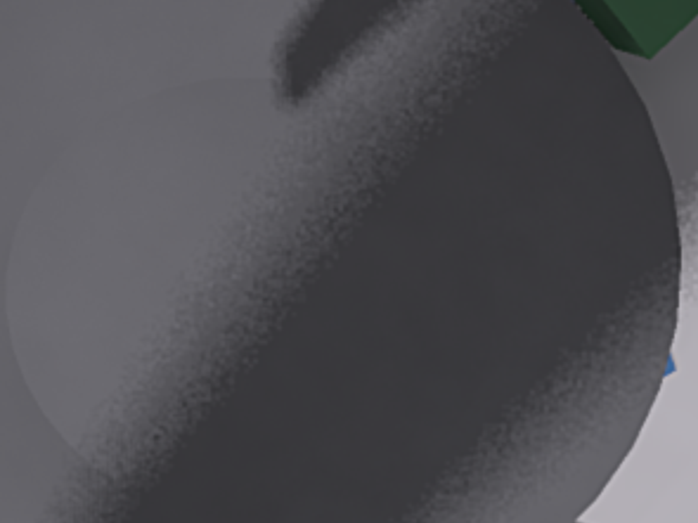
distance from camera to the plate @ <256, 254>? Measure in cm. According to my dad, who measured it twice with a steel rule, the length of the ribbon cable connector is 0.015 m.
20.8 cm.
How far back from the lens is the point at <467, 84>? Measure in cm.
18.7 cm.
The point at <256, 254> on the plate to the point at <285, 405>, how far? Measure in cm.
5.1 cm.
